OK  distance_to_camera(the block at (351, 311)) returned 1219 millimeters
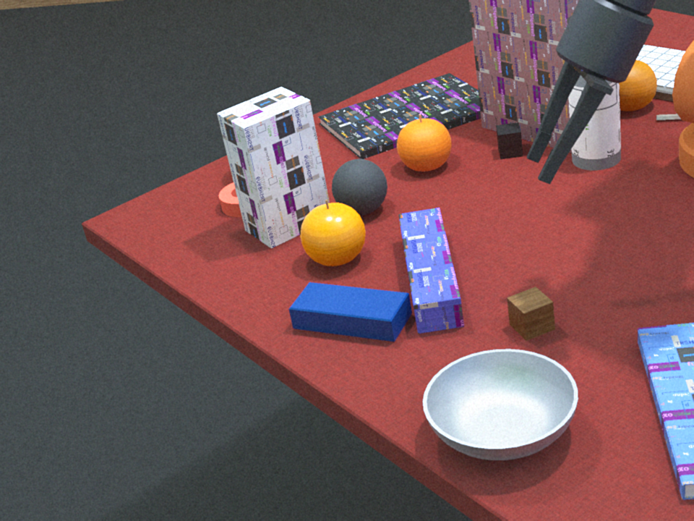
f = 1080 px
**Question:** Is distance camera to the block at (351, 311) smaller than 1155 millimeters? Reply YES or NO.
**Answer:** NO.

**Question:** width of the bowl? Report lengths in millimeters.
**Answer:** Approximately 145 millimeters.

